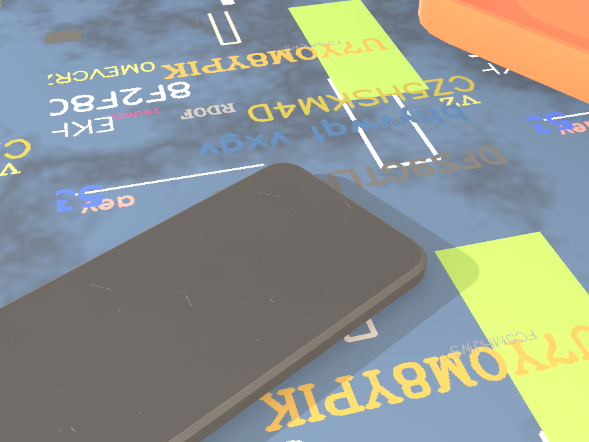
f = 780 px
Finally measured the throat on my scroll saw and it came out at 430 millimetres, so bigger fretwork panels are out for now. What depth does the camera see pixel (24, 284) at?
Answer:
261 millimetres
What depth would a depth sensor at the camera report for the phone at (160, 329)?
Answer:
236 millimetres
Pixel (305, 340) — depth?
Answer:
233 millimetres
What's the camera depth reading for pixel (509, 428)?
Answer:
220 millimetres
